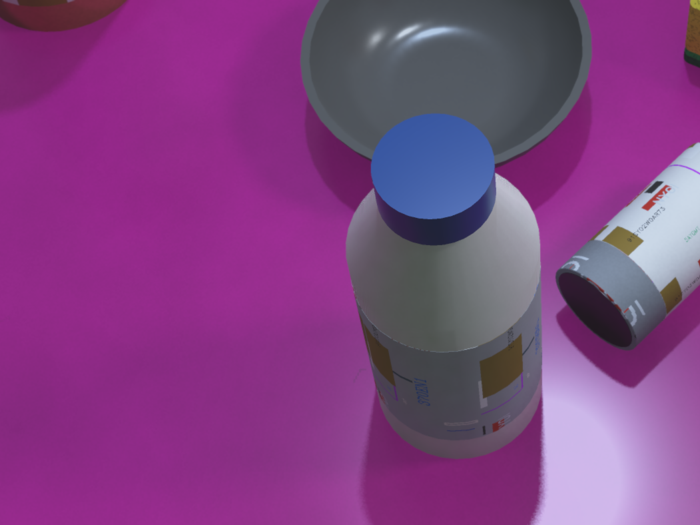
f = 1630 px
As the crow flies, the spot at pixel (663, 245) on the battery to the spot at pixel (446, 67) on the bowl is 11.3 centimeters.
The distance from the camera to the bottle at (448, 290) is 40.9 centimeters.
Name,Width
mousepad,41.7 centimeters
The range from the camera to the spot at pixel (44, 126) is 57 centimeters.
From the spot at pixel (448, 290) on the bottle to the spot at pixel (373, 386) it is 10.6 centimeters.
